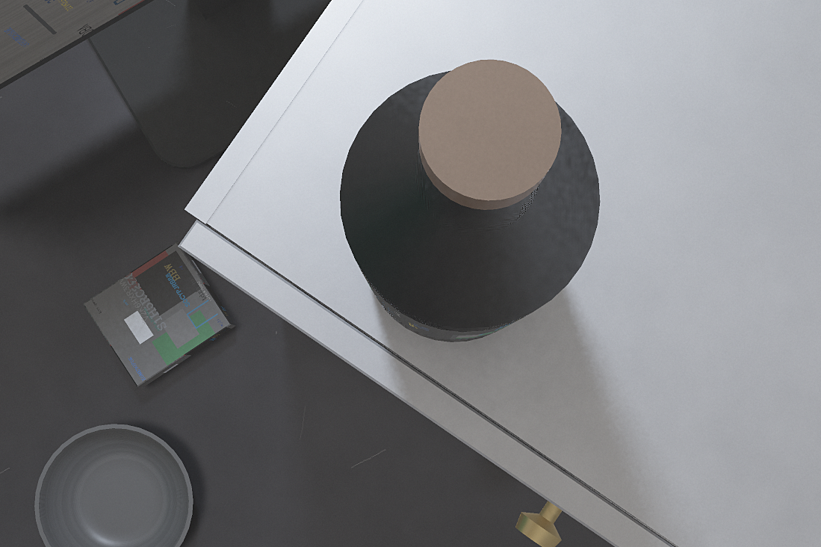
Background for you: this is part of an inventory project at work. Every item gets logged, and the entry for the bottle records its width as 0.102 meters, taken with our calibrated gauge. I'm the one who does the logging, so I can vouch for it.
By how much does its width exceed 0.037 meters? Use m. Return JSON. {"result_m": 0.065}
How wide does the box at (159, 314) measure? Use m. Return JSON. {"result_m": 0.113}
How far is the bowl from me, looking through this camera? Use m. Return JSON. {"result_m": 1.405}
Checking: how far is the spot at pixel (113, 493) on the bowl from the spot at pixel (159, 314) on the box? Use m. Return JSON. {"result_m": 0.186}
